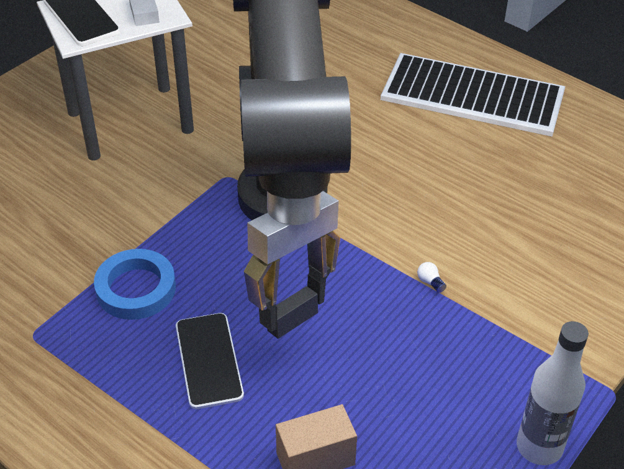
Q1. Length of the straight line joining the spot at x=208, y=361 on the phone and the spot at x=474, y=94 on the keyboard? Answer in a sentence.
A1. I'd say 2 ft.

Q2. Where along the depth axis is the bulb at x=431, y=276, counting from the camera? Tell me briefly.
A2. Around 5 ft.

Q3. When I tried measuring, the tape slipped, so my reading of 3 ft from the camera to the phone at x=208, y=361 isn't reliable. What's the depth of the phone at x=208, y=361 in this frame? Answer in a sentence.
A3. That's 5 ft.

